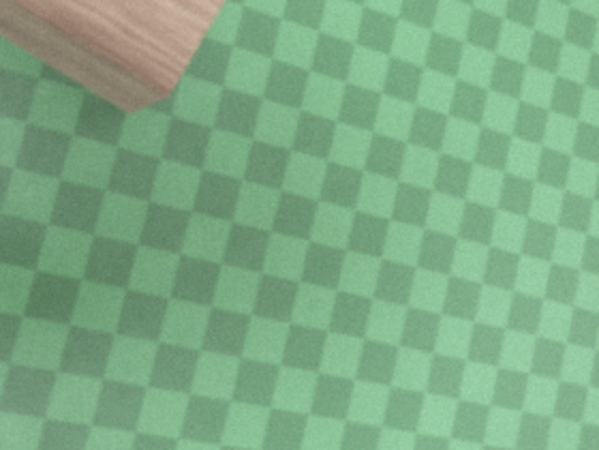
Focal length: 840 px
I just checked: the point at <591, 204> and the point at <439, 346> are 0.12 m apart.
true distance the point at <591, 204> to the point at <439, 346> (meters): 0.12
